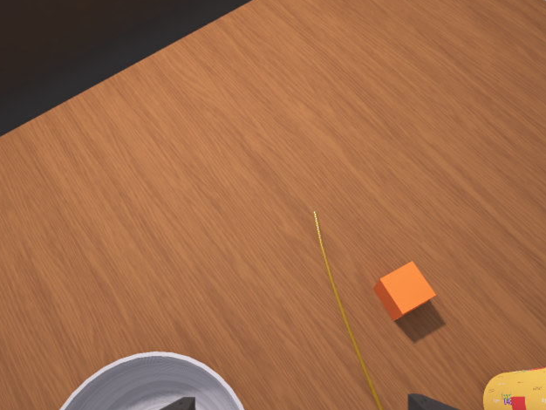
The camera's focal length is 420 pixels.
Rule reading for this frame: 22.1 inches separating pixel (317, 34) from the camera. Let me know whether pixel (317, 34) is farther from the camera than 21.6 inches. yes
